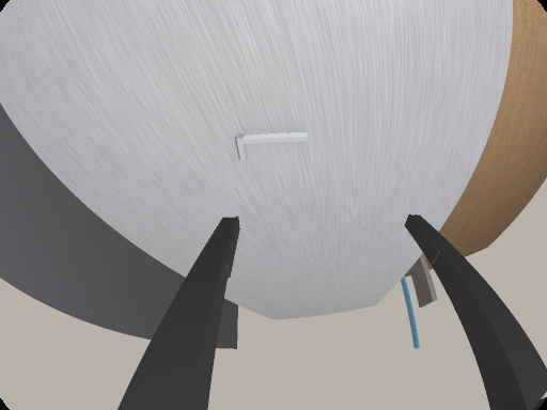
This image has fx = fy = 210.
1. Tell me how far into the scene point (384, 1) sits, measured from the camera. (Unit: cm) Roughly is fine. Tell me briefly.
Roughly 7 centimetres from the viewpoint.
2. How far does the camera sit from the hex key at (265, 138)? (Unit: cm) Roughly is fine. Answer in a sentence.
The depth is 16 centimetres.
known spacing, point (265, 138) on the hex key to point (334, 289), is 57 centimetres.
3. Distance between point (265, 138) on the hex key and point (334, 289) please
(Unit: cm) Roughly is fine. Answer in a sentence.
It comes to 57 centimetres.
